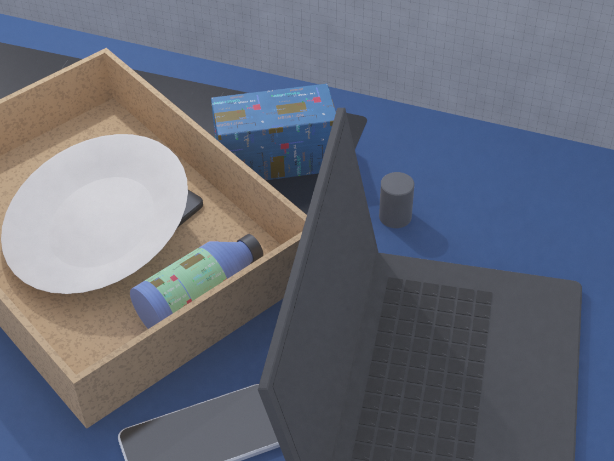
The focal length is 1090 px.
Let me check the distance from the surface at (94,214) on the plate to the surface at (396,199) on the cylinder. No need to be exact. Approximately 34 centimeters
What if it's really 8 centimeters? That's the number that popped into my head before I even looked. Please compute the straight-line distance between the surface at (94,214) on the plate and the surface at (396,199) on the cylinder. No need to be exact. Approximately 34 centimeters
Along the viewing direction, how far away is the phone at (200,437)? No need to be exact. Approximately 104 centimeters
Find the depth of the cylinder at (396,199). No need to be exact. Approximately 120 centimeters
